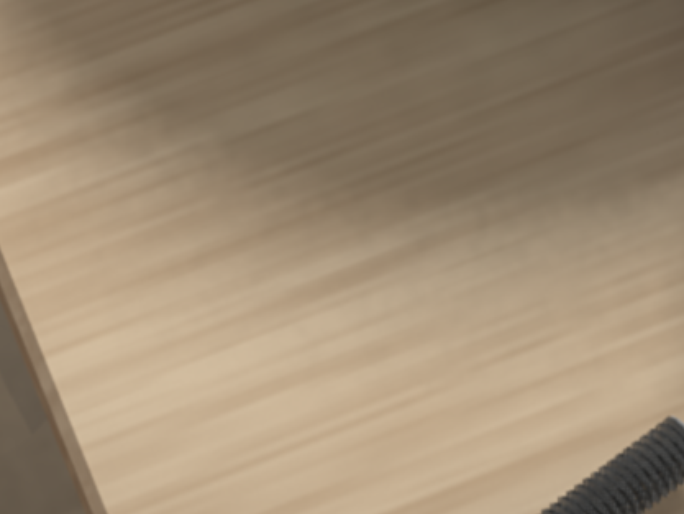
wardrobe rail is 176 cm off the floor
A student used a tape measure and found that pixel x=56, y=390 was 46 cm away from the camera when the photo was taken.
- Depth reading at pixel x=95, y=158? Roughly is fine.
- 48 cm
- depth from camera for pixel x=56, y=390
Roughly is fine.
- 46 cm
